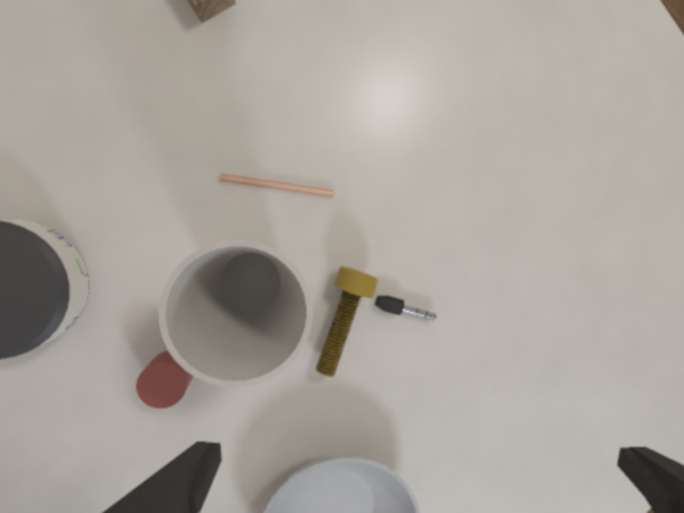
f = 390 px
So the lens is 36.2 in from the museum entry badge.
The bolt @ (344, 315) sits 11.1 in from the camera.
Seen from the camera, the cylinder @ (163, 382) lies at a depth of 10.2 in.
